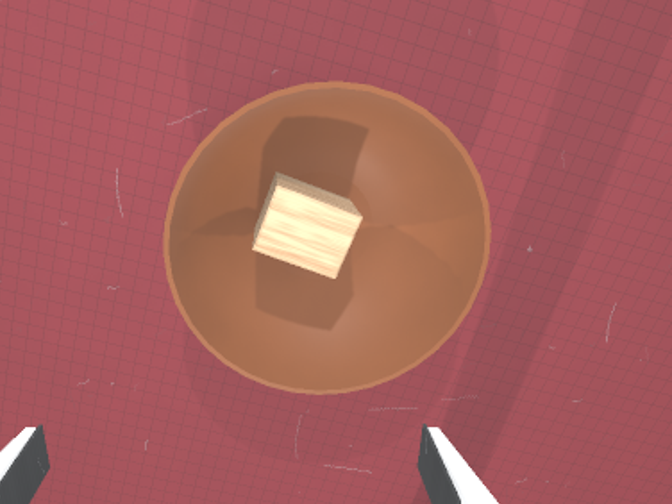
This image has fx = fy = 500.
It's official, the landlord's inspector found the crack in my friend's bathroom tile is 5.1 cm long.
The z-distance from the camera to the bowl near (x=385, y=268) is 33.7 cm.
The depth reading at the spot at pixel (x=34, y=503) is 37.2 cm.
